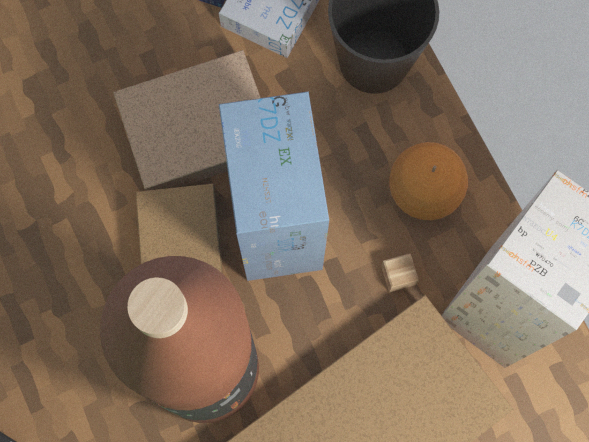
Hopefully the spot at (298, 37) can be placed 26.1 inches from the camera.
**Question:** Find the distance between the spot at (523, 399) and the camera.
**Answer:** Around 32.8 inches.

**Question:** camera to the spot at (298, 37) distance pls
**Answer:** Estimated at 35.7 inches.

